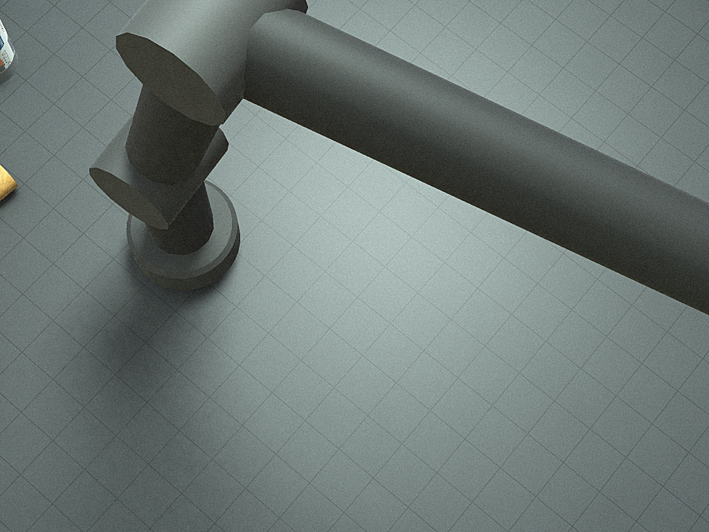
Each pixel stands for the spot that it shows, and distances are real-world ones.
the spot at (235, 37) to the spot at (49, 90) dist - 20 inches
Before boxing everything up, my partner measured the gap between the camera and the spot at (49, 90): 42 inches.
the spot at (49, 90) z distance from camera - 42 inches
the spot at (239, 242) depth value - 39.7 inches
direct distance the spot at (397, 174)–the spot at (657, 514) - 13.6 inches
